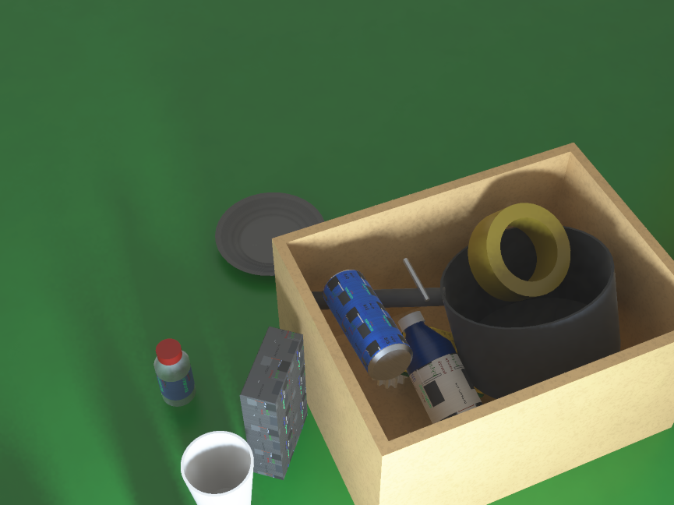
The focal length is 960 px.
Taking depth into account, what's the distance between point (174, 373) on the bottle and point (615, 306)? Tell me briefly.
Around 52.3 cm, point to point.

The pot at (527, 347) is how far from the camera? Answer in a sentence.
The camera is 104.9 cm from the pot at (527, 347).

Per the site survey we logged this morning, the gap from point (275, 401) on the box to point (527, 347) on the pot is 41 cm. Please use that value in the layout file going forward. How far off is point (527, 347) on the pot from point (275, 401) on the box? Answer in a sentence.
It comes to 41 cm.

